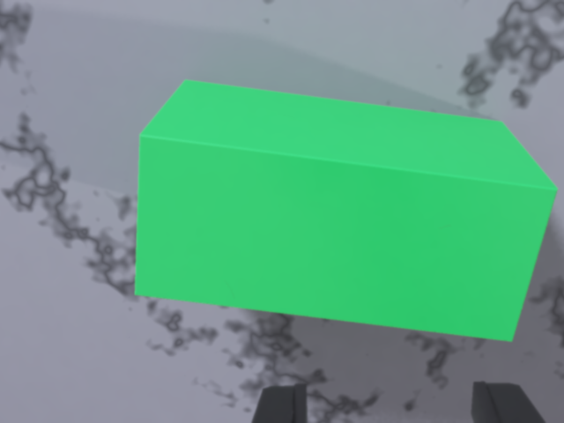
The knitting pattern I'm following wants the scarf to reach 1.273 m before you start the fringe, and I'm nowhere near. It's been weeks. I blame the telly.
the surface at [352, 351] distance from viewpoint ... 0.245 m.
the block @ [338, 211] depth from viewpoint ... 0.163 m.
